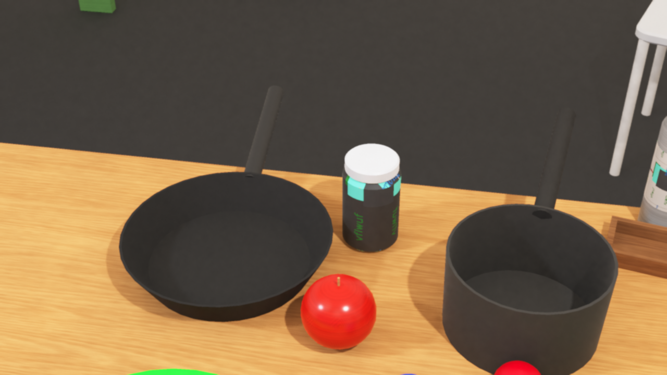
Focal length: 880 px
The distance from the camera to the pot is 990 mm.
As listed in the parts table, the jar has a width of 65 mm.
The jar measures 65 mm across.
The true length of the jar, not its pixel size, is 126 mm.
